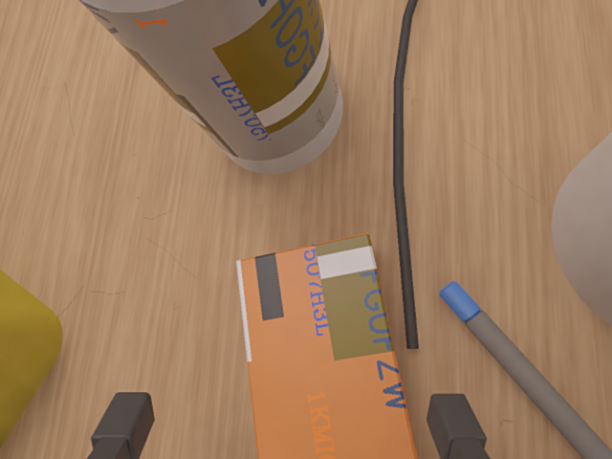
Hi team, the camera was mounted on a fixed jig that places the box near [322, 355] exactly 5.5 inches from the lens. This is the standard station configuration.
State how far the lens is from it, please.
5.5 inches.

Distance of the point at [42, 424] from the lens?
Approx. 7.4 inches.

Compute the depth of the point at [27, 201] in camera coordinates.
Approx. 8.8 inches.

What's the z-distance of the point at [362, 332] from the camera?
Approx. 5.5 inches.

